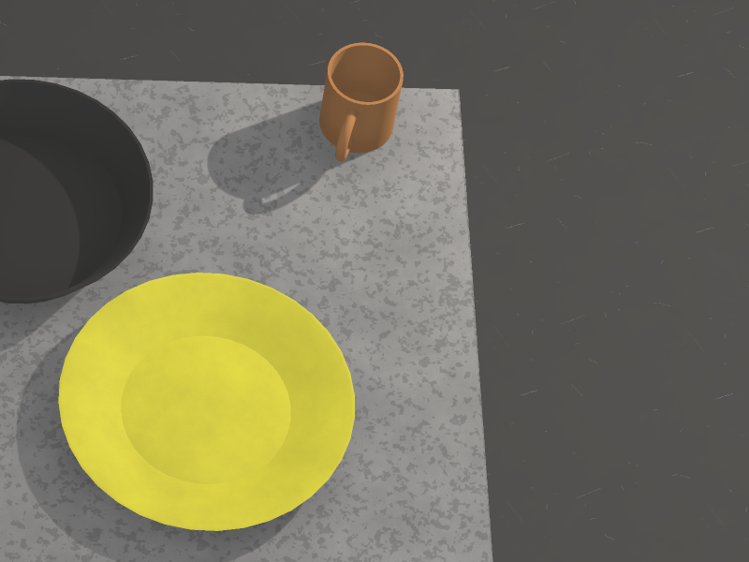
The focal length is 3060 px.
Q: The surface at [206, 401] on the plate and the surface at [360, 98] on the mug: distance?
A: 0.4m
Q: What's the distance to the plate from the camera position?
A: Its depth is about 2.7m.
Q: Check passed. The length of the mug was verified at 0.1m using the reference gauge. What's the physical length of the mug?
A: 0.1m.
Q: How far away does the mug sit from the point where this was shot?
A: That's 2.8m.
